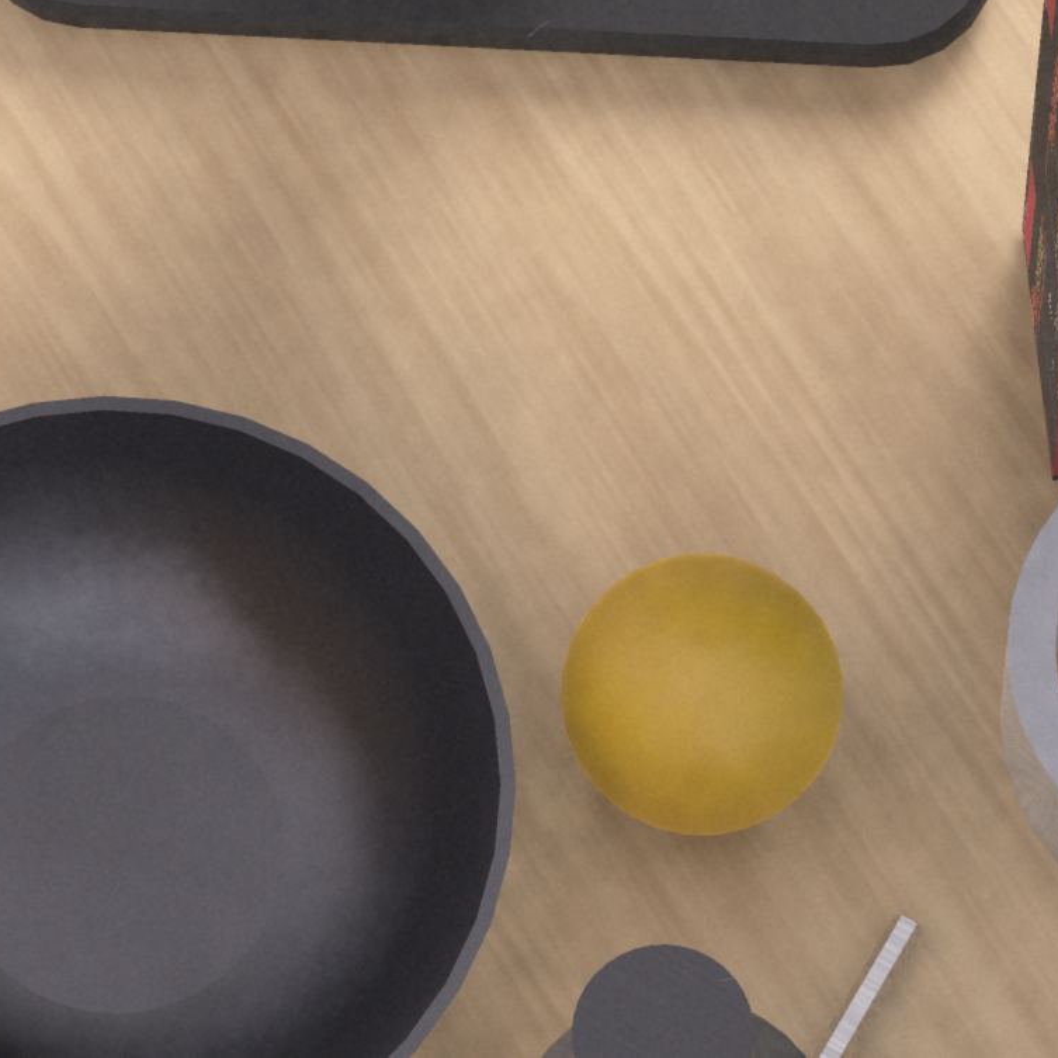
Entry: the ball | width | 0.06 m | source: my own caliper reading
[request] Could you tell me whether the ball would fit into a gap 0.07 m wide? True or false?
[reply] true
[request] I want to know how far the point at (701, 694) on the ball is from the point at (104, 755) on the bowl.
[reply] 0.14 m
